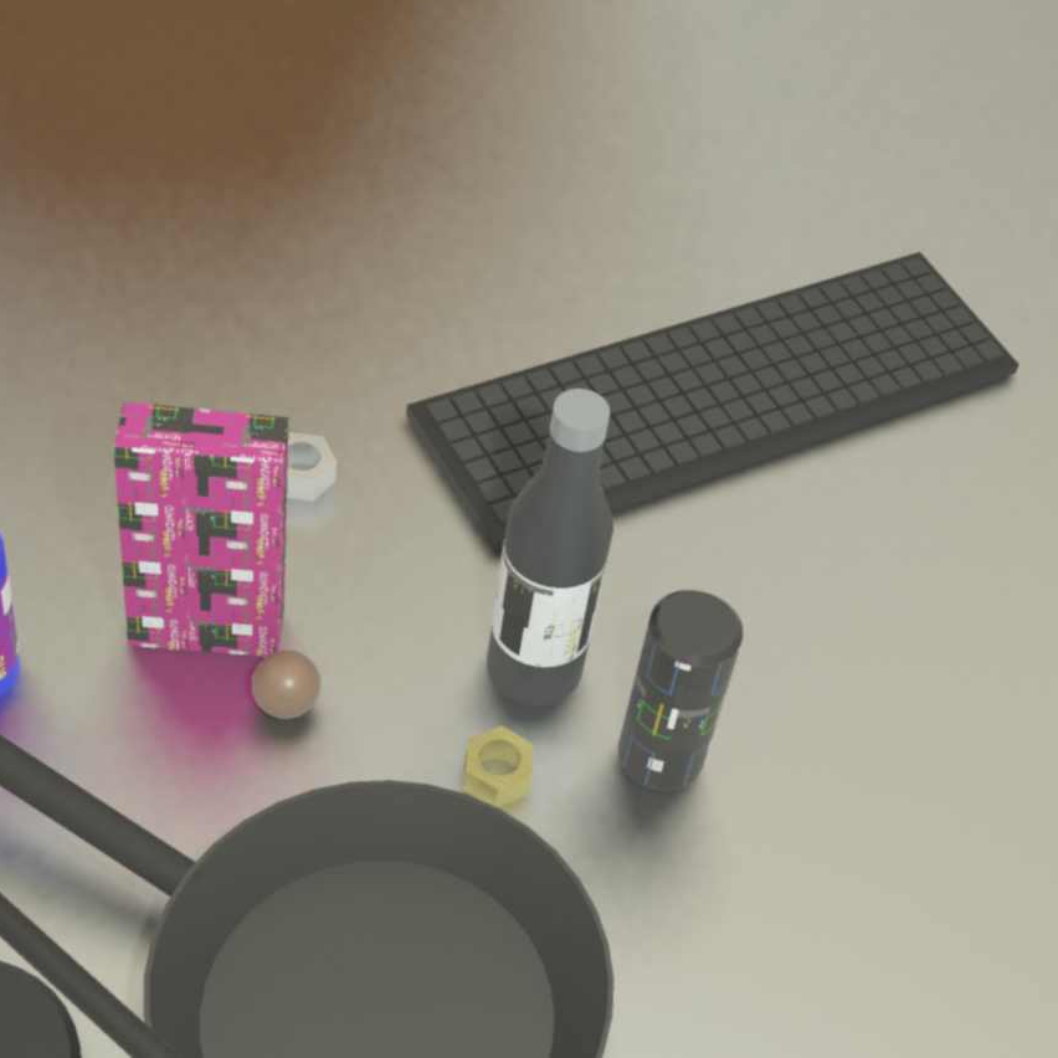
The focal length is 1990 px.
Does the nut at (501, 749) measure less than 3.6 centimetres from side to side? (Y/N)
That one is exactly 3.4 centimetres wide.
Y
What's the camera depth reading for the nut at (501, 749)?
The depth is 103.1 centimetres.
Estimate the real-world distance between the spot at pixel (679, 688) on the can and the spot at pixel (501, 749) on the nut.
Straight line: 11.7 centimetres.
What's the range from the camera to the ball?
That's 100.7 centimetres.
